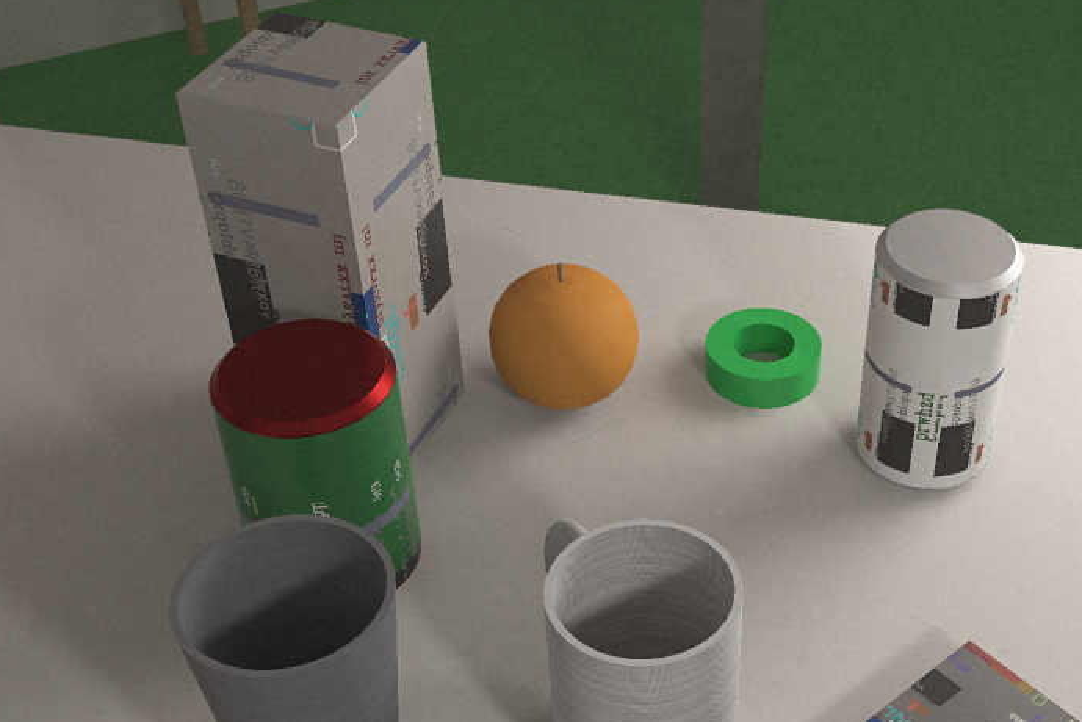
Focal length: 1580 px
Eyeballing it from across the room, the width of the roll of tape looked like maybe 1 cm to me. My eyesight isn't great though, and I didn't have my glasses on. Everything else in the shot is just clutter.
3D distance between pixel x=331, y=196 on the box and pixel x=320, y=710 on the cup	22 cm
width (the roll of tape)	6 cm
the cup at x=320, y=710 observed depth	54 cm
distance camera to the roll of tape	79 cm
